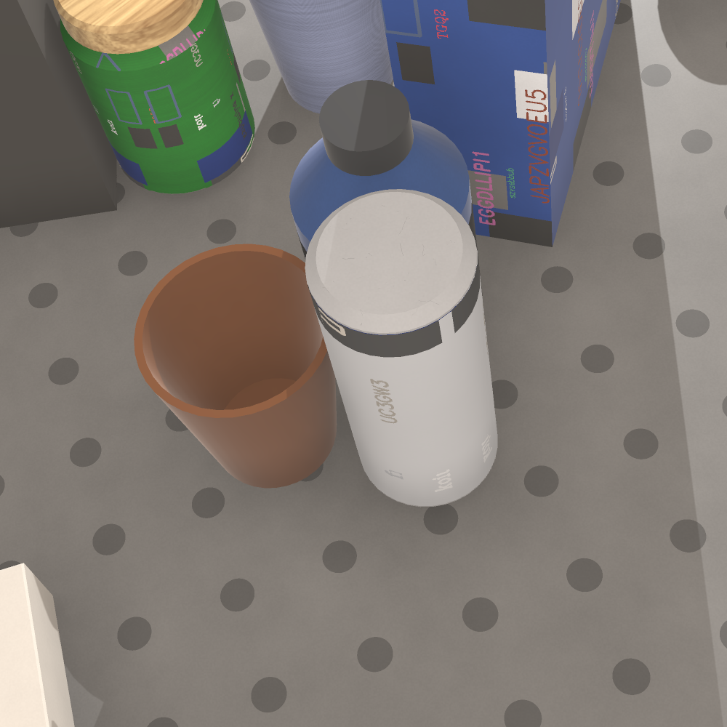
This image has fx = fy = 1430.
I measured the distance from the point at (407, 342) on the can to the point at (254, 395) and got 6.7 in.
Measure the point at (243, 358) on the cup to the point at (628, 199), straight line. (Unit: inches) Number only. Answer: 7.9
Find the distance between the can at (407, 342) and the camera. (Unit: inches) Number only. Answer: 19.3
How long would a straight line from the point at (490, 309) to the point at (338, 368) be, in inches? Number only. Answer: 5.8
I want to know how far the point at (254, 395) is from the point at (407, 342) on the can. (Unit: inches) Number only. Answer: 6.7
